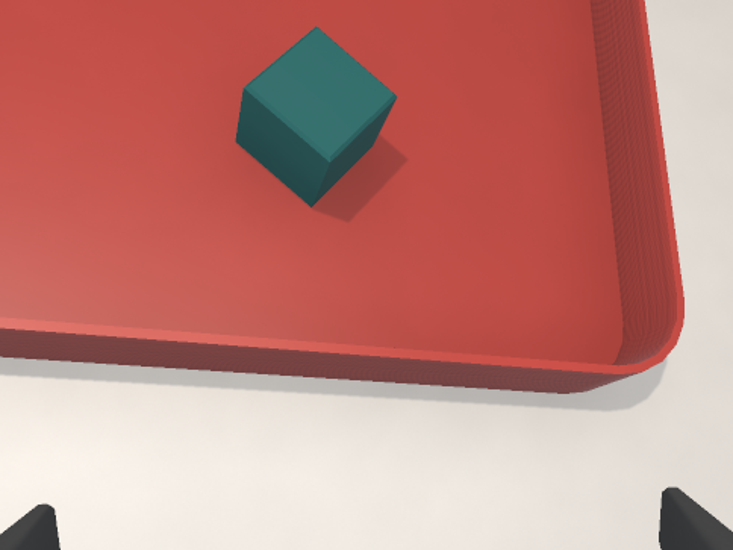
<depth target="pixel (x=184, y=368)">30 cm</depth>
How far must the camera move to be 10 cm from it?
20 cm.
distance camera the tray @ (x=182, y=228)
About 31.7 cm.
